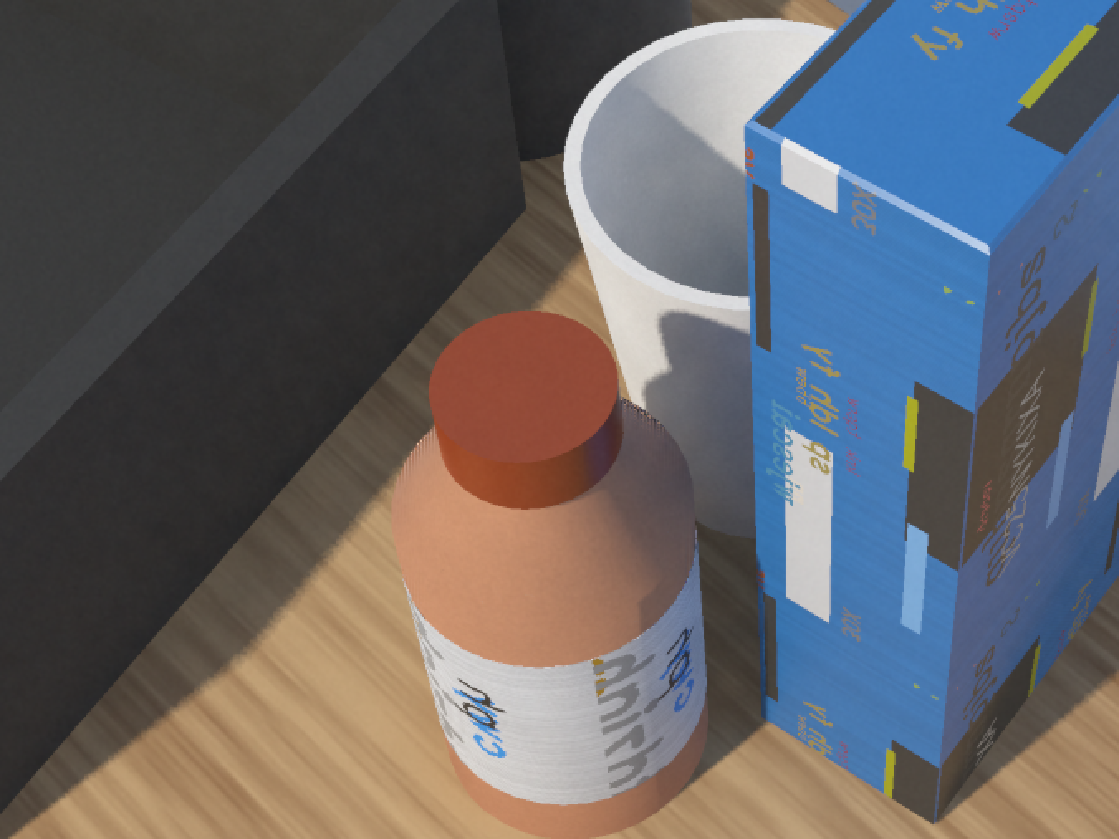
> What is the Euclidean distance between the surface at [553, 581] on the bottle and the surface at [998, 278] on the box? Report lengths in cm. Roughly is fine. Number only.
10
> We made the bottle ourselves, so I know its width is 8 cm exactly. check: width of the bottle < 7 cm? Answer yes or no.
no
